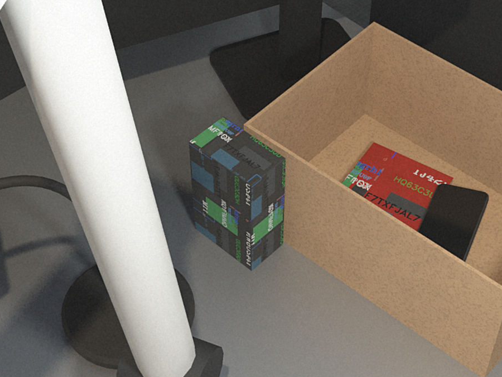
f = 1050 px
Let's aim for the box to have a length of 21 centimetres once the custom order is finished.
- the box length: 19 centimetres.
